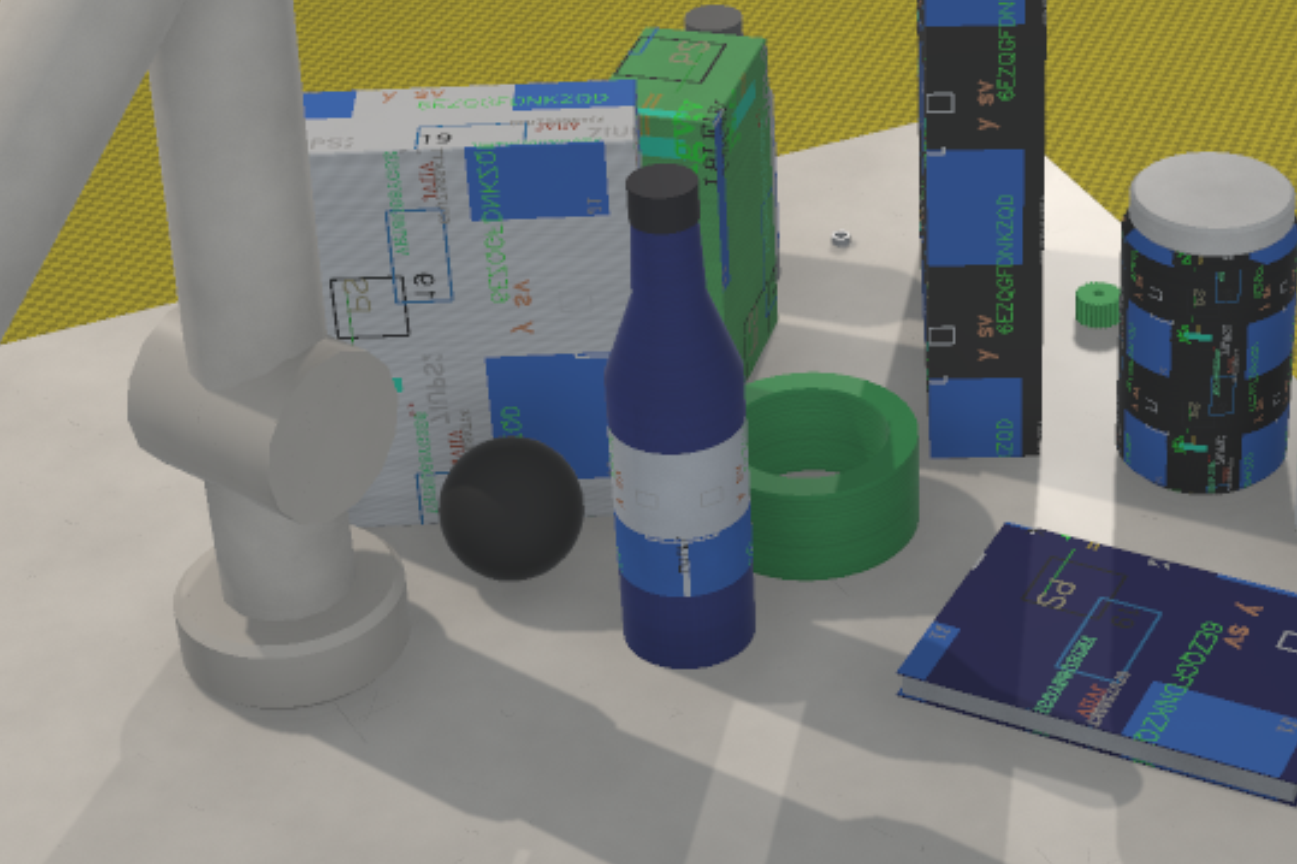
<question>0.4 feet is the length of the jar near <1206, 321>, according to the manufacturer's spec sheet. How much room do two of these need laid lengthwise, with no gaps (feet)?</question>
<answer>0.8</answer>
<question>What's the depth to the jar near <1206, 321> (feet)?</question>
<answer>3.4</answer>
